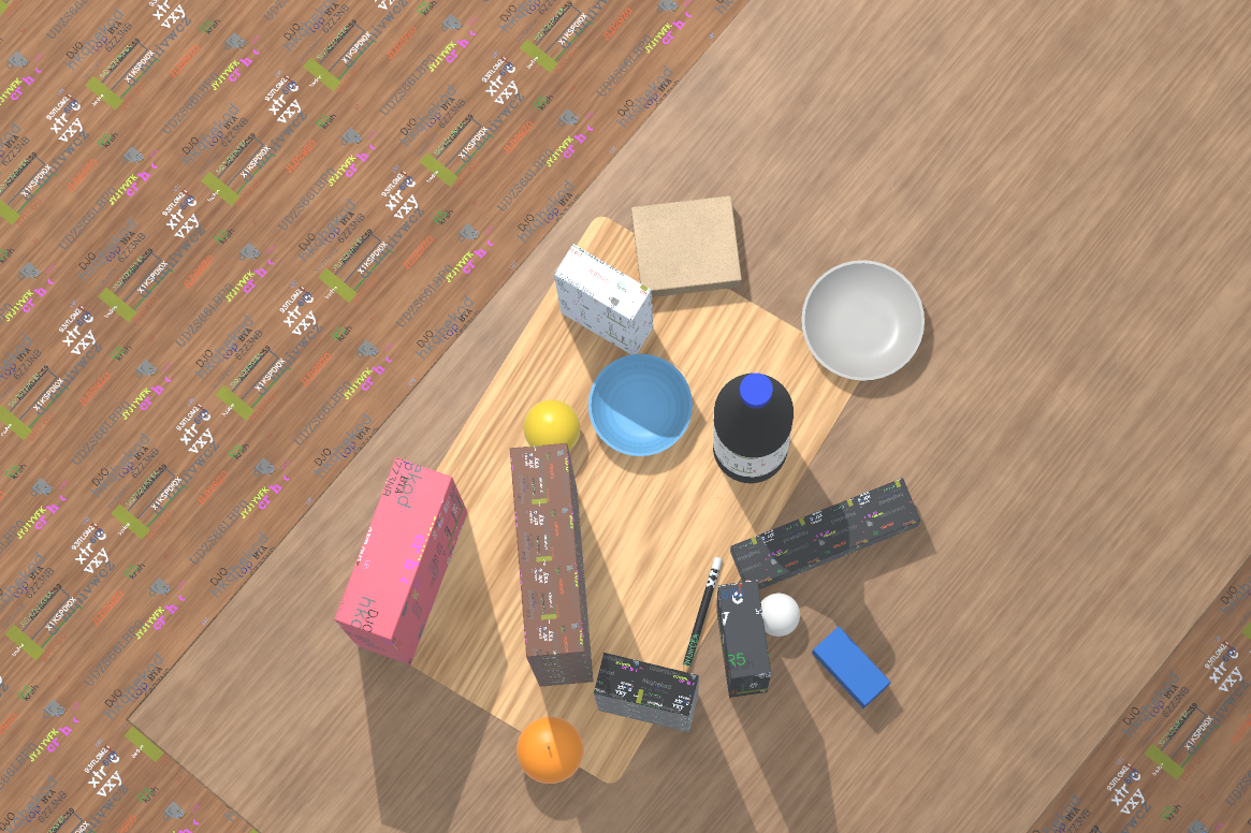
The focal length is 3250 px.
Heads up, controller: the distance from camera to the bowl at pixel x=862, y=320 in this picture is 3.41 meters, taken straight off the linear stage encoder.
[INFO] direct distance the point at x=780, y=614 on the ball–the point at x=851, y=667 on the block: 0.09 meters
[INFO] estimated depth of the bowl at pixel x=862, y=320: 3.41 meters
